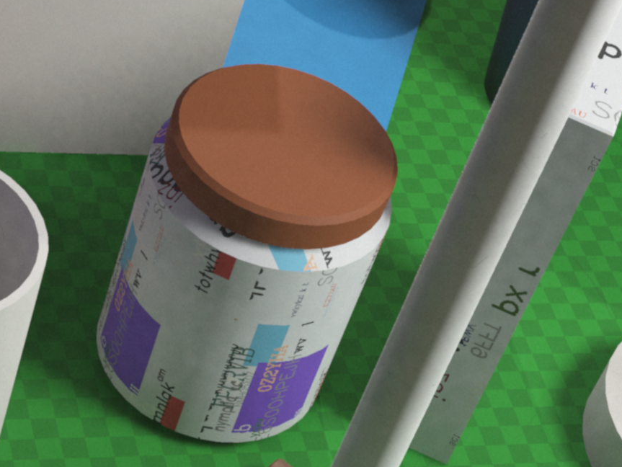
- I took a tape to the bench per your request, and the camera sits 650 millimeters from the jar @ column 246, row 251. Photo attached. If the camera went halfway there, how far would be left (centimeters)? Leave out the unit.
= 32.5
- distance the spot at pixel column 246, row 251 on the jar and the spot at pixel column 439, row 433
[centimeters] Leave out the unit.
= 12.5
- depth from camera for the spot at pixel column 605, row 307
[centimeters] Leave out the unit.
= 82.8
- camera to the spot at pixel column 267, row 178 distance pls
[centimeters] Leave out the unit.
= 65.1
